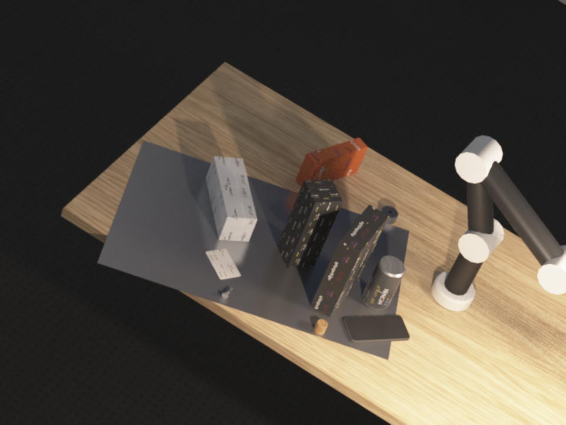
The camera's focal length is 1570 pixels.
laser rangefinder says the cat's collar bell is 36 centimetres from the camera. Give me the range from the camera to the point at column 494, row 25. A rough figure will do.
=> 584 centimetres
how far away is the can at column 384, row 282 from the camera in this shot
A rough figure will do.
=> 357 centimetres
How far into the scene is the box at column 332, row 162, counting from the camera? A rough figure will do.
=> 384 centimetres
